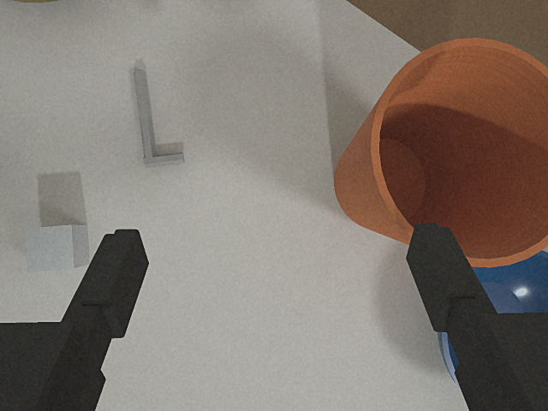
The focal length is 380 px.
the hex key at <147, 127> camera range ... 21 centimetres
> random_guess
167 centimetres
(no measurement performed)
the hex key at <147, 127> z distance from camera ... 21 centimetres
